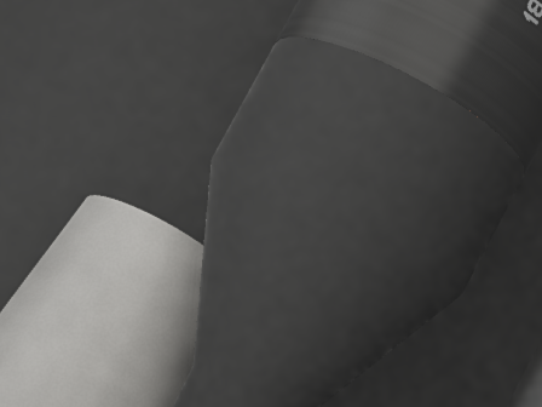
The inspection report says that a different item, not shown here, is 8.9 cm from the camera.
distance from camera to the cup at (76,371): 61 cm
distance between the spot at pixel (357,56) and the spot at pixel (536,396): 10 cm
